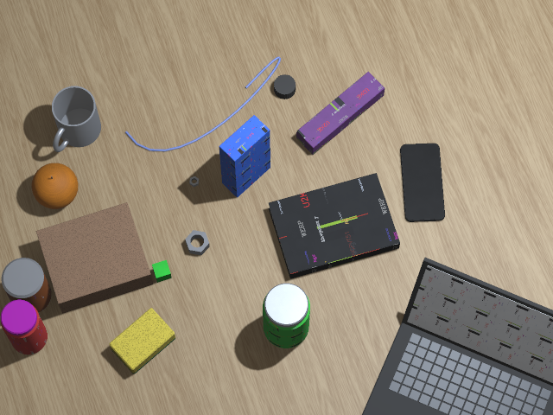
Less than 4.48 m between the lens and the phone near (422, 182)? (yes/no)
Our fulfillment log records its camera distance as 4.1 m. Yes.
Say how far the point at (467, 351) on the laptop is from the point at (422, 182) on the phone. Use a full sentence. From the point at (467, 351) on the laptop to the point at (422, 182) on the phone it is 0.44 m.
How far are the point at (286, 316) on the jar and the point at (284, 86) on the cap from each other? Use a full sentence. A straight line from the point at (286, 316) on the jar to the point at (284, 86) on the cap would be 0.67 m long.
